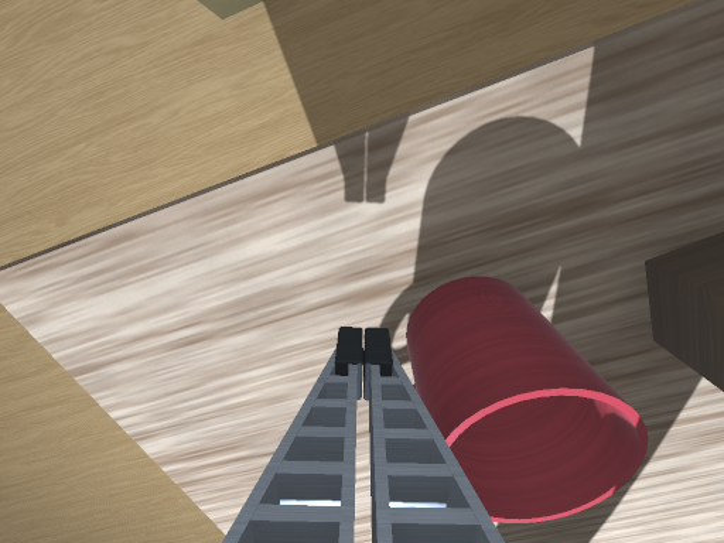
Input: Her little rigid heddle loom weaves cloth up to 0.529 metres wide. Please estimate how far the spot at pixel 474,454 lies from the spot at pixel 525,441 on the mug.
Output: 0.027 metres
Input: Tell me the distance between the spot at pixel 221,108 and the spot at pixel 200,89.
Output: 0.062 metres
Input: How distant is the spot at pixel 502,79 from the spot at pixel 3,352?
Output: 1.76 metres
